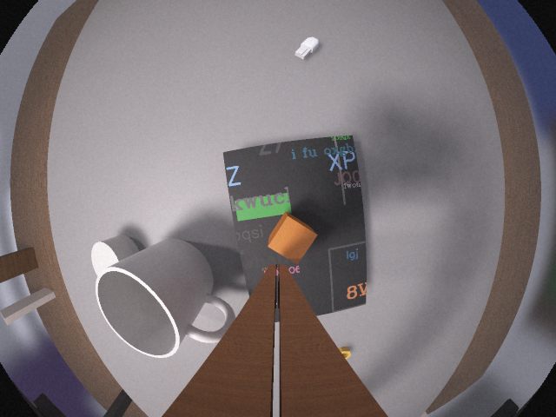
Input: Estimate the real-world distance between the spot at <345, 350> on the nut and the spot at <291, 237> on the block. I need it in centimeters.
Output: 20.1 cm
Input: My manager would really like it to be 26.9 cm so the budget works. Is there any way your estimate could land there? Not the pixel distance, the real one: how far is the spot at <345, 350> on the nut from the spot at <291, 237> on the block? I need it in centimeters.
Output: 20.1 cm
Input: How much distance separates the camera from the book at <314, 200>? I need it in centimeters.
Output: 16.8 cm
